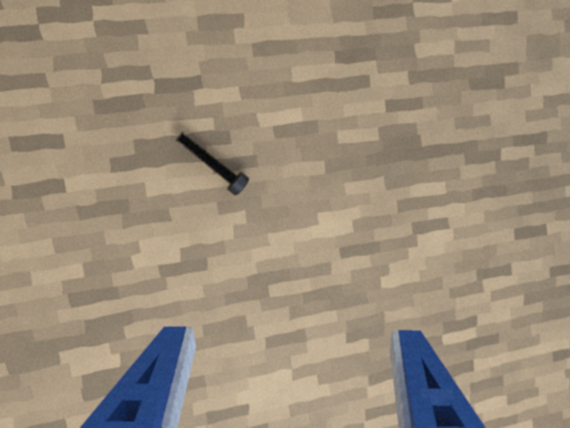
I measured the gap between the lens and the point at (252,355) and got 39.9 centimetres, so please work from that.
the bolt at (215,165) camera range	36.5 centimetres
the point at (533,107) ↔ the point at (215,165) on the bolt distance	24.8 centimetres
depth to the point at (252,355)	39.9 centimetres
